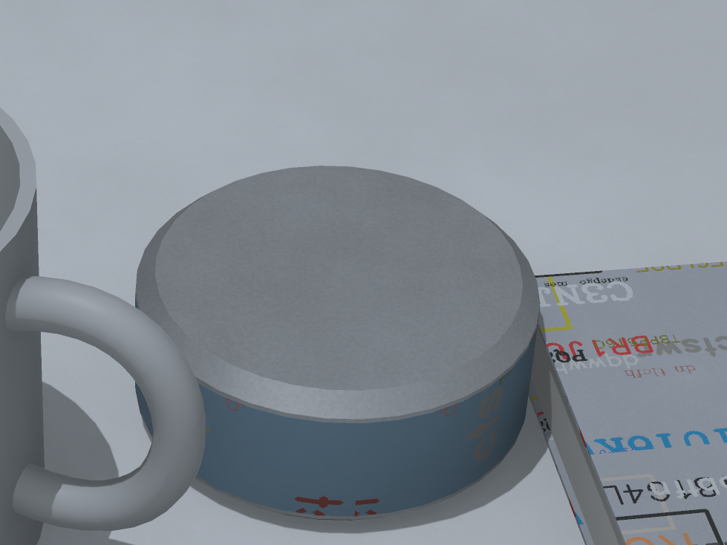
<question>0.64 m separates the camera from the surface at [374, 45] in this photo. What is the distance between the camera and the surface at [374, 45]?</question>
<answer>0.64 m</answer>
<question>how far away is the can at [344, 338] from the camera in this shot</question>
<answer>0.485 m</answer>
